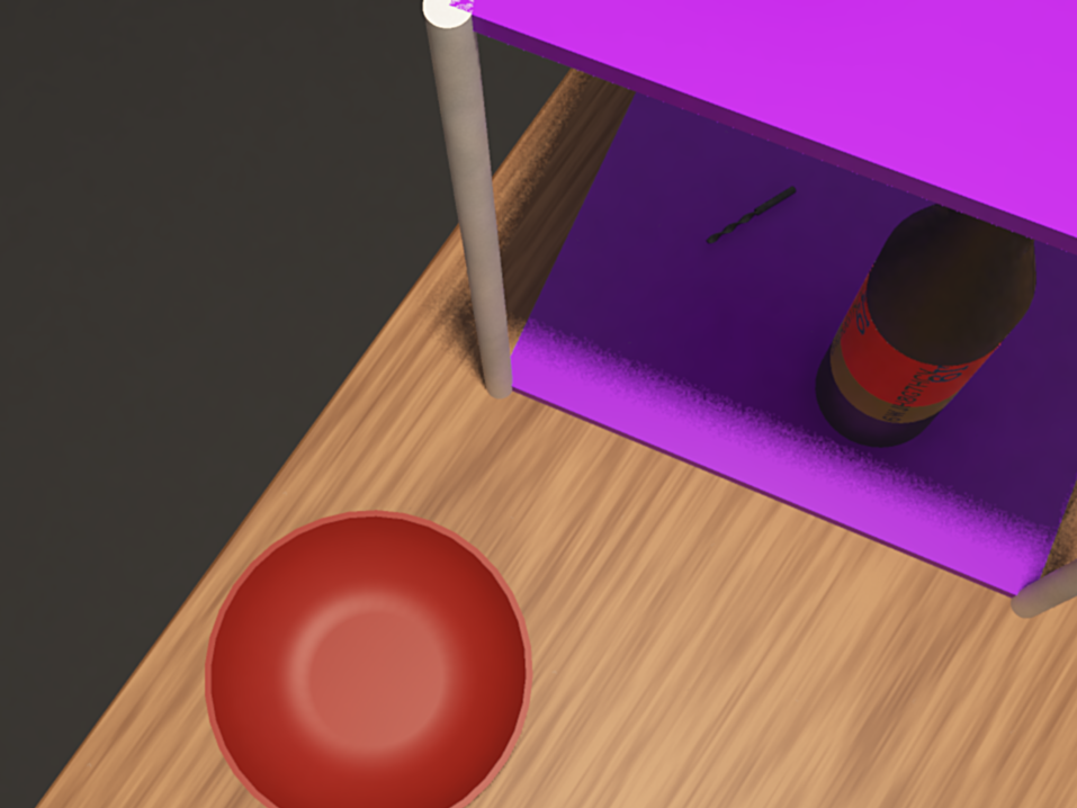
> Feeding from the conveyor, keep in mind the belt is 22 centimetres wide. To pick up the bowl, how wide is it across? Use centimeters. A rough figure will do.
15
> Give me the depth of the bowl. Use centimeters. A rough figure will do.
65
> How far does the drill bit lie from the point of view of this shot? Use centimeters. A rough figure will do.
68
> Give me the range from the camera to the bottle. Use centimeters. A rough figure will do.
52
